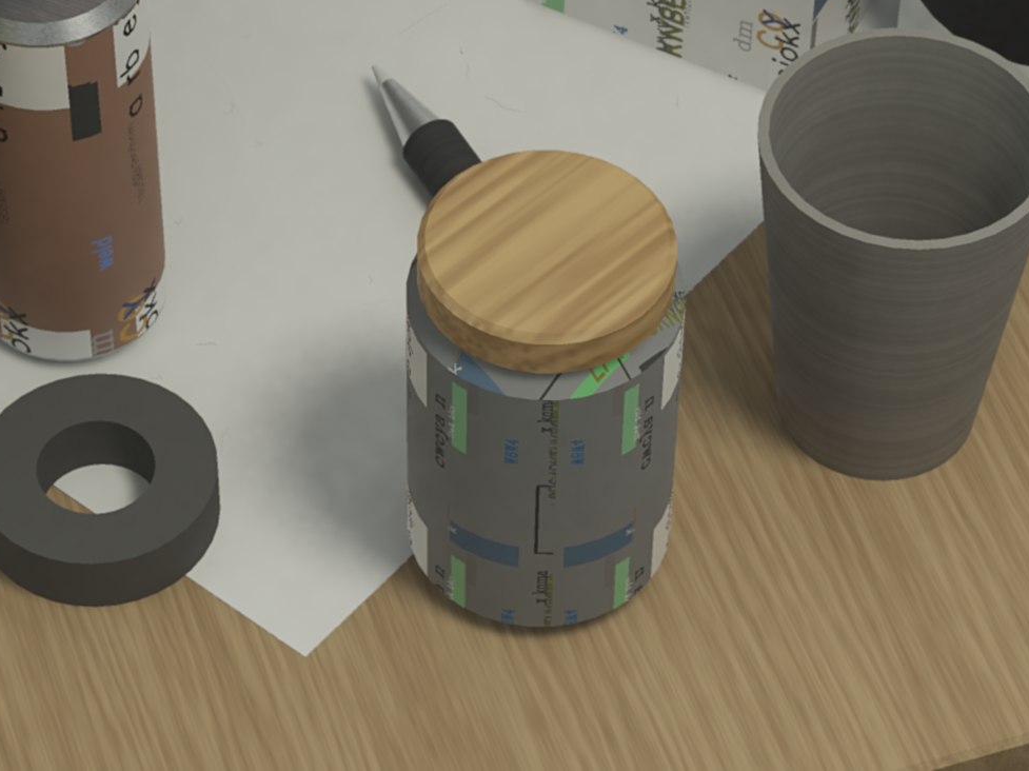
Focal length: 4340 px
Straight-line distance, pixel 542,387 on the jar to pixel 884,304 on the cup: 4 in.
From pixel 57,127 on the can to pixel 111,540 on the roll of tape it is 4 in.
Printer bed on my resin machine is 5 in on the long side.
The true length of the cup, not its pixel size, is 5 in.
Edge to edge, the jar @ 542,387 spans 3 in.
